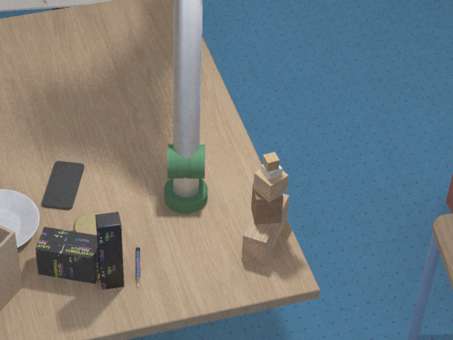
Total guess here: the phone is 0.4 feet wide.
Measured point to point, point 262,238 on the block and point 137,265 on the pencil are 0.9 feet apart.
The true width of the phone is 0.2 feet.
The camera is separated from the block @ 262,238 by 7.8 feet.
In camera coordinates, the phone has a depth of 8.5 feet.
